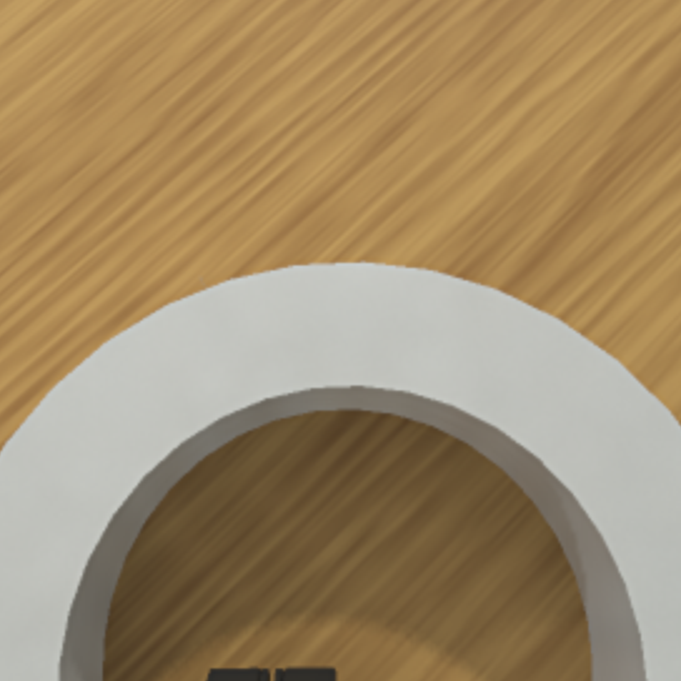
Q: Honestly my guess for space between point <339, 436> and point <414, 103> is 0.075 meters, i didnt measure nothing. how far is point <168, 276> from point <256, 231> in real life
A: 0.017 meters
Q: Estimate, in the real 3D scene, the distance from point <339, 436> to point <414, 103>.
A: 0.062 meters
